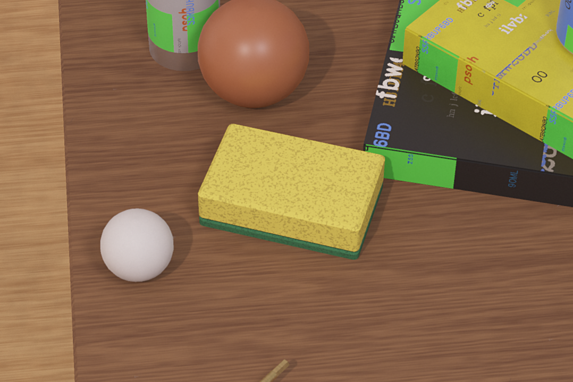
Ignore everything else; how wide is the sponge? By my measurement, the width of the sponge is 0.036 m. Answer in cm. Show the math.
Physical span ≈ 3.6 cm (from the question)
There's nothing to calculate: the width is 3.6 cm.
